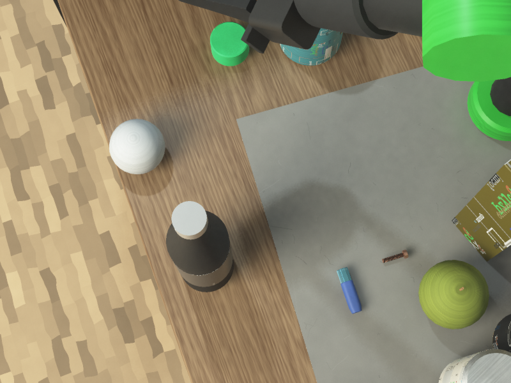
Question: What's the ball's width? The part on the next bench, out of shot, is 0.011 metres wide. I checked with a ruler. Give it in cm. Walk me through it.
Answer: Depth ≈ 94.7 cm
Edge pixels: (109, 146), (165, 146)
Span in the image = 165 - 109 = 56 px
Focal length ≈ 870 px
Real span = depth × span in the image / focal length = 94.7 × 56 / 870 = 6.1 cm
